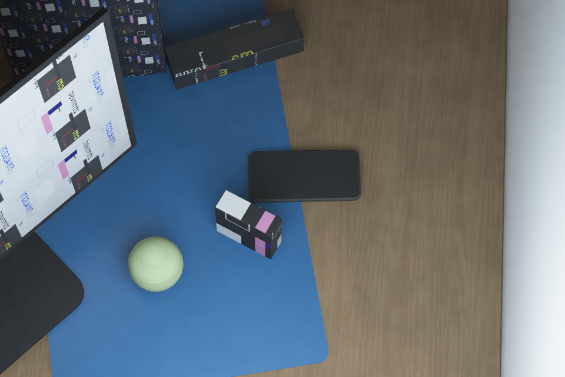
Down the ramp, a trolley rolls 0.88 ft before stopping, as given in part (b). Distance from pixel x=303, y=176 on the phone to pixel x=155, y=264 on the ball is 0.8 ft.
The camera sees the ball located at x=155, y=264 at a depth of 5.6 ft.
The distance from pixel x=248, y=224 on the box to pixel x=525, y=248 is 1.1 ft.
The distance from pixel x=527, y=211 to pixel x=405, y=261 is 0.7 ft.
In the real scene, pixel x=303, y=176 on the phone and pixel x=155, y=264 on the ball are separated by 0.8 ft, point to point.
